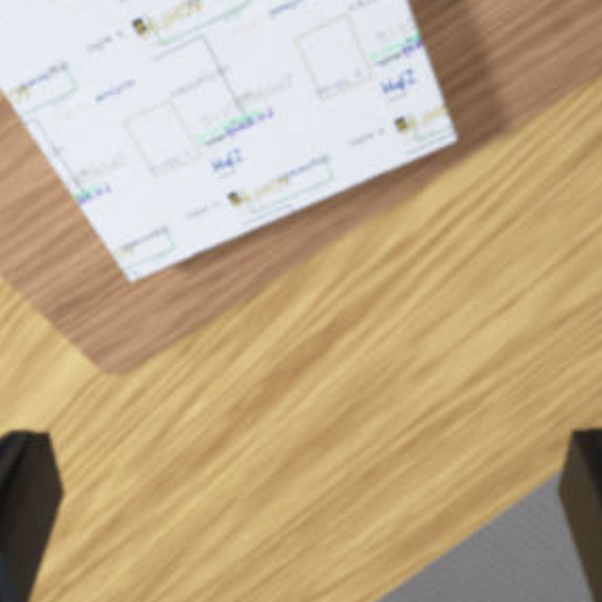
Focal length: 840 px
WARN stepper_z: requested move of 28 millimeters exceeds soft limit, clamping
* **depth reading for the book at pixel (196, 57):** 351 millimeters
